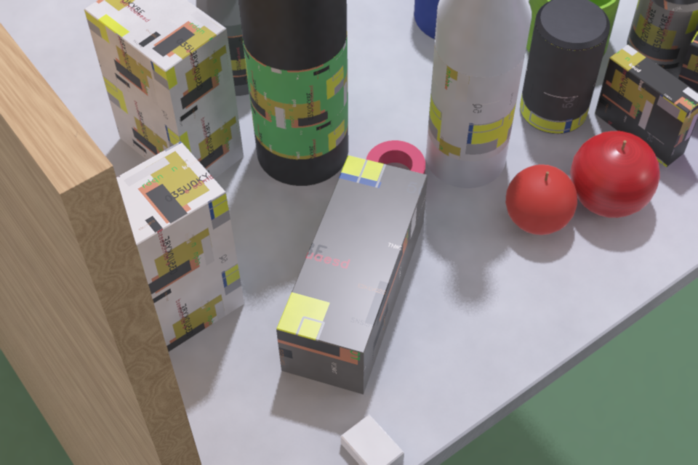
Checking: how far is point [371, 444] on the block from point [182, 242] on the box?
Around 0.215 m.
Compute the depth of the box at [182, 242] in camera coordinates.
Around 0.817 m.
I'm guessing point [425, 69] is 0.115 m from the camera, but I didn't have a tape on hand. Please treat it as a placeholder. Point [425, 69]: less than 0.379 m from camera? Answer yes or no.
No.
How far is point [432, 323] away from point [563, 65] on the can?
Around 0.259 m.
